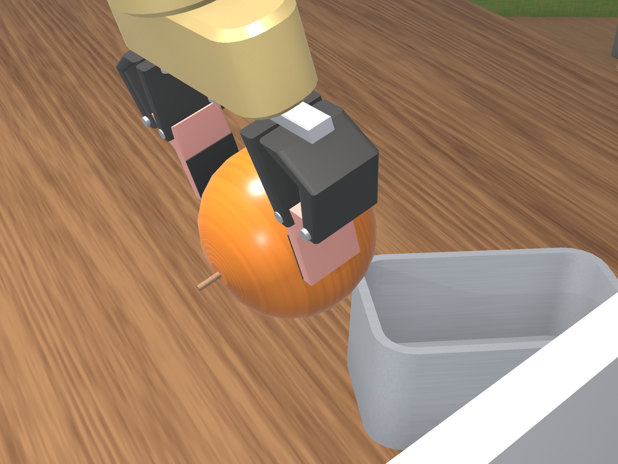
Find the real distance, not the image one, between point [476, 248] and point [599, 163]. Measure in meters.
roughly 0.194 m
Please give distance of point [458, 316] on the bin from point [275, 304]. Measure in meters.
roughly 0.228 m
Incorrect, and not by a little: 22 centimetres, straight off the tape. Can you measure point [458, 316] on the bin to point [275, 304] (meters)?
0.22 m
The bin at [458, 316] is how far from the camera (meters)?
roughly 0.543 m
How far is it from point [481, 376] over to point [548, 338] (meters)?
roughly 0.116 m
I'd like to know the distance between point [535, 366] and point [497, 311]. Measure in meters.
roughly 0.352 m
